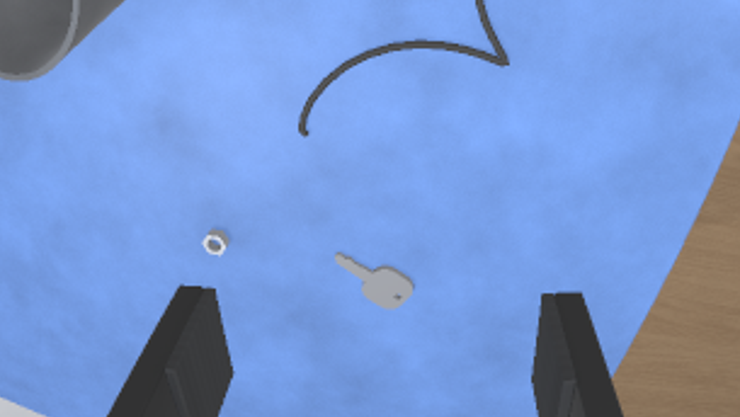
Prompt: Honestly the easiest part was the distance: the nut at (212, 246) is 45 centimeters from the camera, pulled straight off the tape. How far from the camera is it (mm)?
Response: 450 mm

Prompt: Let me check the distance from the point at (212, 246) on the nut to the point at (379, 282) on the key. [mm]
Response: about 122 mm

